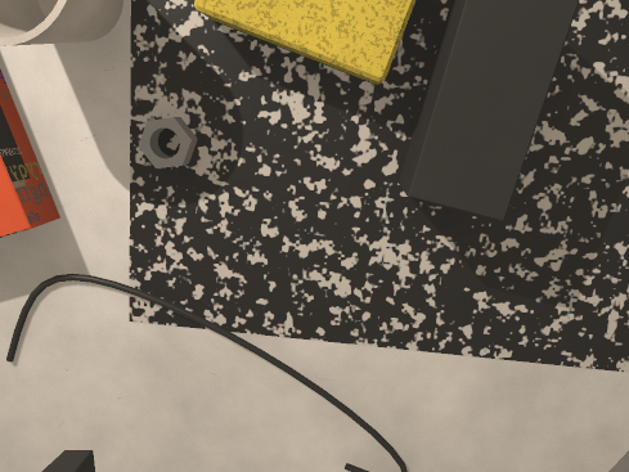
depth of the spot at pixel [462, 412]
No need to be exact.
Around 35 cm
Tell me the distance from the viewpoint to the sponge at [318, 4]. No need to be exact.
Around 28 cm
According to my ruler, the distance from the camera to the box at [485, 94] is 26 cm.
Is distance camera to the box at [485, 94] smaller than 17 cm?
No
